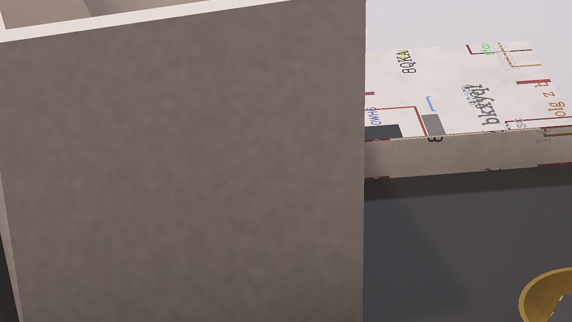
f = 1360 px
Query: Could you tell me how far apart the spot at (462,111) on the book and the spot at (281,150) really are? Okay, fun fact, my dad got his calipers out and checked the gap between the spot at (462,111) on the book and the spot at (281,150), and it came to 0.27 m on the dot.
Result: 0.27 m
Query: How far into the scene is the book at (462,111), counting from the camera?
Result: about 0.981 m
